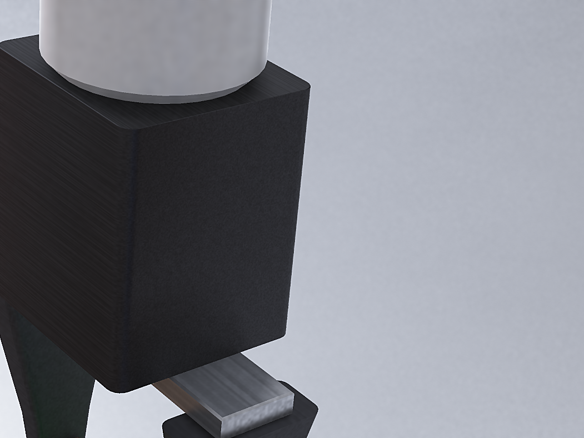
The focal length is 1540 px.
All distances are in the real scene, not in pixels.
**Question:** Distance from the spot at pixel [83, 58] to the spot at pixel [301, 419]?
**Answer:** Approx. 8.8 cm

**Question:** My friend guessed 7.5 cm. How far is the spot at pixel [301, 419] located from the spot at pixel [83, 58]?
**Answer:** Approx. 8.8 cm

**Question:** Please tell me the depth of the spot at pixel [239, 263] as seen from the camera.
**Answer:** Approx. 32 cm

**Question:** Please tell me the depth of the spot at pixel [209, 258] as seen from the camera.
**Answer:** Approx. 31.4 cm

